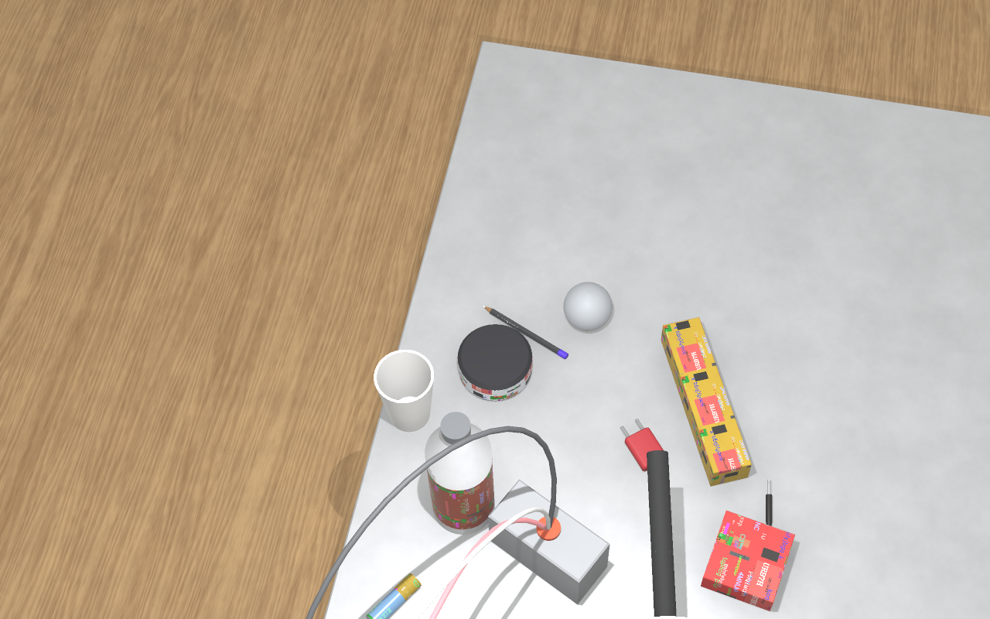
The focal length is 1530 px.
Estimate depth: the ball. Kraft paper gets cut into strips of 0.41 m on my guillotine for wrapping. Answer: 1.74 m.
